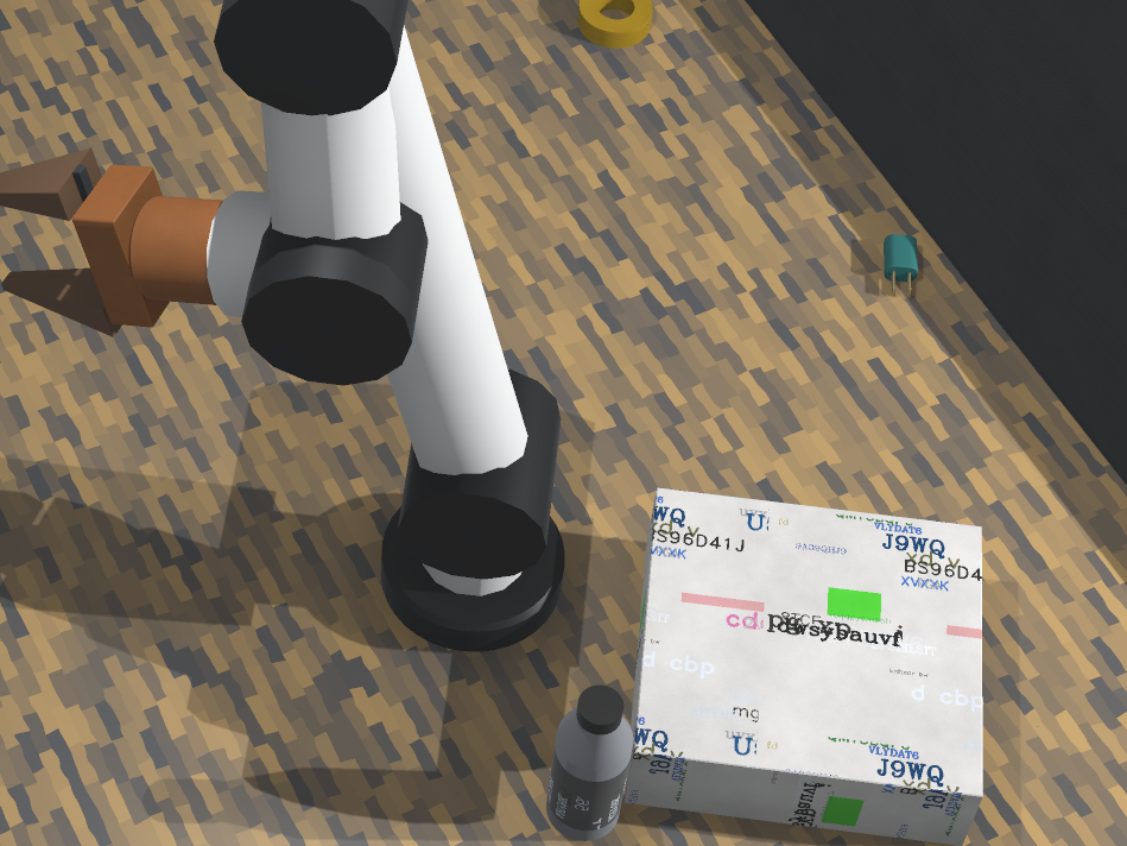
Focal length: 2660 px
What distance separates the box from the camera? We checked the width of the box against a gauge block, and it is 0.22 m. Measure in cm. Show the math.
Physical span ≈ 22.0 cm (from the question)
Opposite edges: (637, 646), (981, 687)
Span in the image = sqrt((981 - 637)^2 + (687 - 646)^2) = 346 px
Distance from the camera = focal length * physical span / span in the image = 2660 * 22.0 / 346 = 169.1 cm
